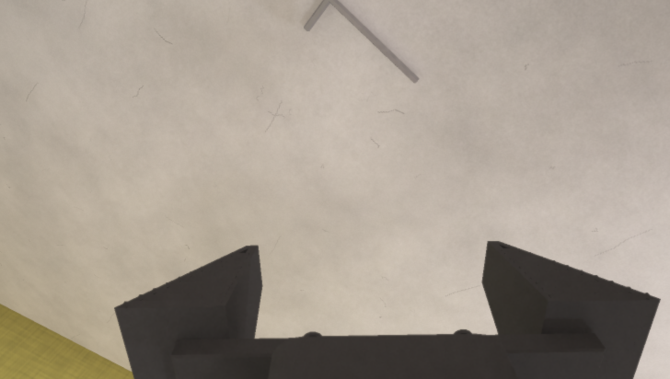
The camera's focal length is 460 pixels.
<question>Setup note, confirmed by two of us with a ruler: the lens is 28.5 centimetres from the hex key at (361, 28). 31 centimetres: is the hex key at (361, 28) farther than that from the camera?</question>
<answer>No.</answer>
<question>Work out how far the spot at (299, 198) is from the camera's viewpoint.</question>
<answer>38.6 centimetres.</answer>
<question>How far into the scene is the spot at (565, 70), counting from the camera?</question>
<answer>26.3 centimetres.</answer>
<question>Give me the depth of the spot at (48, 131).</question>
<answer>44.7 centimetres.</answer>
